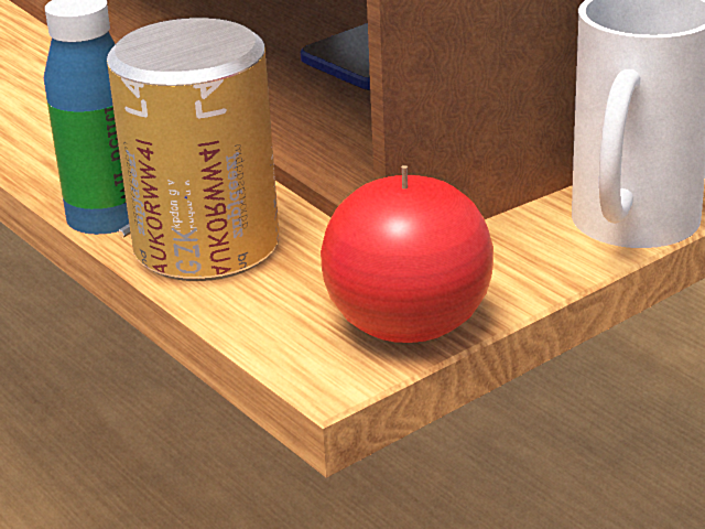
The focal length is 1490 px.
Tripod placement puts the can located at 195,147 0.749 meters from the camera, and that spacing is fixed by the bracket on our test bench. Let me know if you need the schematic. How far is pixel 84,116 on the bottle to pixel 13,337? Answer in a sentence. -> The distance from pixel 84,116 on the bottle to pixel 13,337 is 1.245 meters.
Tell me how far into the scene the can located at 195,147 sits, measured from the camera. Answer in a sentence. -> Measured from the camera, the can located at 195,147 is 0.749 meters away.
